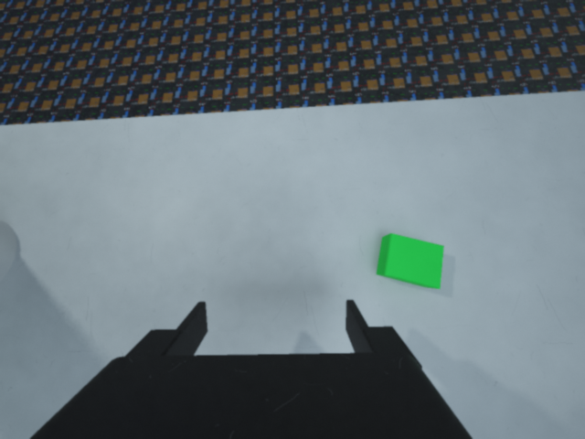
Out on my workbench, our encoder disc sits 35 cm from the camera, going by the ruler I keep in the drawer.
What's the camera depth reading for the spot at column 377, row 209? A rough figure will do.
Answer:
approximately 22 cm
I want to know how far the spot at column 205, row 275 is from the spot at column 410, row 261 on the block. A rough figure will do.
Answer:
approximately 20 cm
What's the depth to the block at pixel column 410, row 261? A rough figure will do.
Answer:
approximately 18 cm
